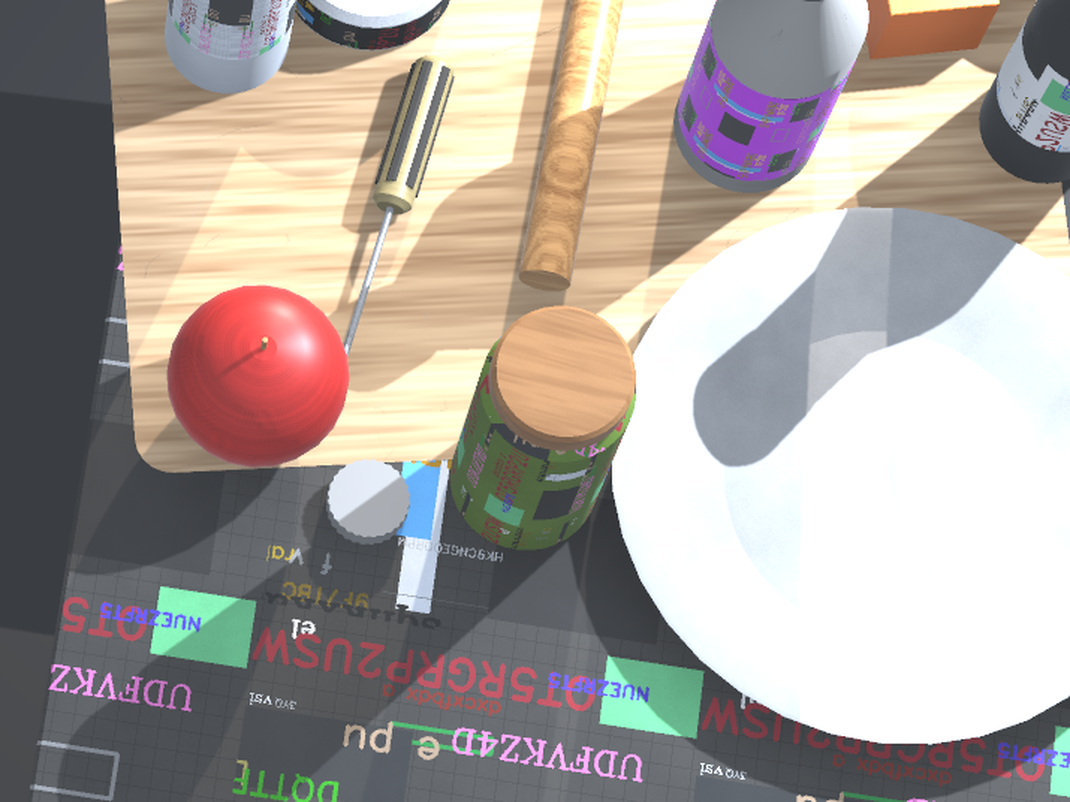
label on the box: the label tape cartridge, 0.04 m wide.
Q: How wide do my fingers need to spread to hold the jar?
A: 0.07 m.
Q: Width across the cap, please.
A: 0.04 m.
